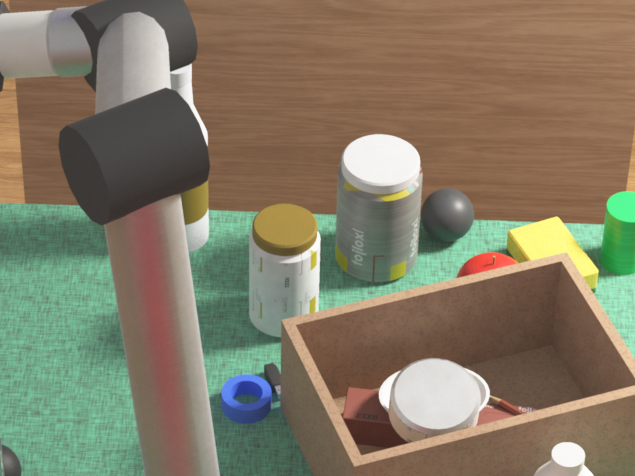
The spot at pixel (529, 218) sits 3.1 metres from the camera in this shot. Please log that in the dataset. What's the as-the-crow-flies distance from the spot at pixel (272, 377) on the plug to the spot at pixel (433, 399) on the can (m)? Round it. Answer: Approximately 0.2 metres.
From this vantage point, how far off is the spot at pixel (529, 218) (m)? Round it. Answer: 3.1 metres.
